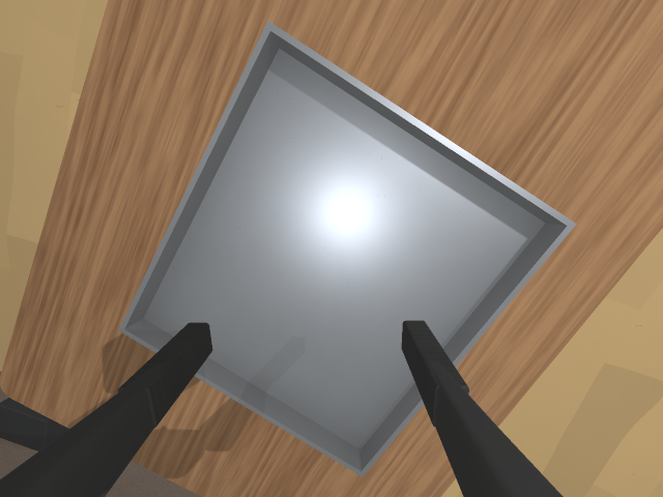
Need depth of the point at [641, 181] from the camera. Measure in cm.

The depth is 18 cm.

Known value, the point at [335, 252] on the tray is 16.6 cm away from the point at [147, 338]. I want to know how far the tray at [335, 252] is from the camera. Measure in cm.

It's 20.4 cm away.

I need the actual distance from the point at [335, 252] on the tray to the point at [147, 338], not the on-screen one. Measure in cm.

I get 16.6 cm.

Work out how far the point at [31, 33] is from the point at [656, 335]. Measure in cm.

Straight line: 51.4 cm.

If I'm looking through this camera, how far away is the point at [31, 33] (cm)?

Depth: 19.5 cm.

